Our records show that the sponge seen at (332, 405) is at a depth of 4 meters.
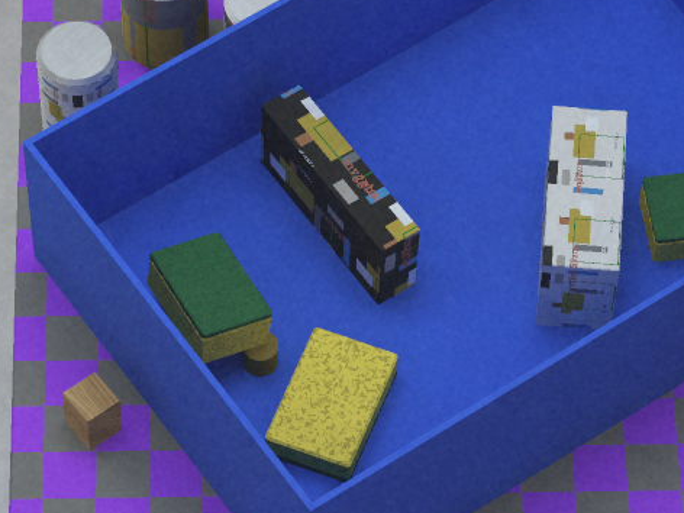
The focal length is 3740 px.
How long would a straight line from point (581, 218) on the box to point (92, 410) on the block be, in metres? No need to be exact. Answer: 0.6 meters
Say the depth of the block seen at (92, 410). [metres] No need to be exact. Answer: 4 meters
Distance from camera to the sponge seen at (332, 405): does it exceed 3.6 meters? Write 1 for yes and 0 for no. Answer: 1
